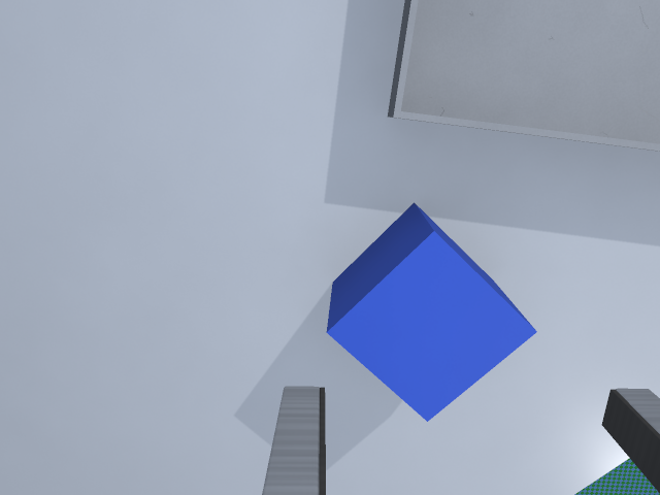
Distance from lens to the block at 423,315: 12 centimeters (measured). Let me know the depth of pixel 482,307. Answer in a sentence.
The depth is 11.9 centimeters.

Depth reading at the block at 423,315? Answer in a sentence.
The depth is 12 centimeters.

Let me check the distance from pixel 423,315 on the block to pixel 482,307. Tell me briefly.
1.5 centimeters

